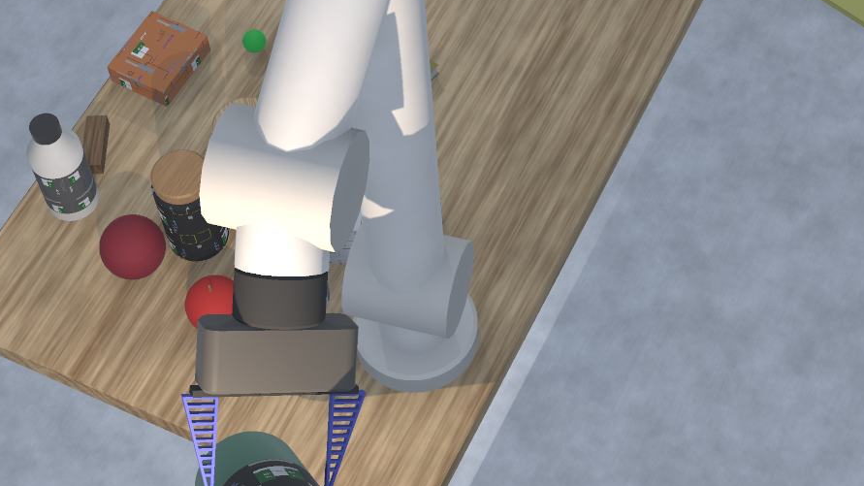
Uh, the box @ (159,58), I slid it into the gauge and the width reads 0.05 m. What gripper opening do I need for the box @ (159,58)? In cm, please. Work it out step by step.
True size = 5.0 cm (your figure)
There's nothing to calculate: the width is 5.0 cm.
